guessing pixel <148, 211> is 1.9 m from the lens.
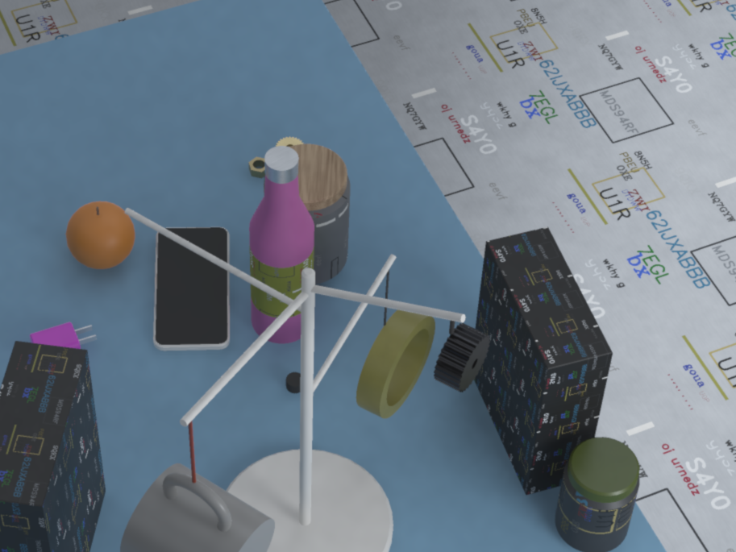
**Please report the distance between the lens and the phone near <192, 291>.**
1.89 m

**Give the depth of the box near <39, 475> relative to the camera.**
1.5 m

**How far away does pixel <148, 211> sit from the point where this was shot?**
1.96 m

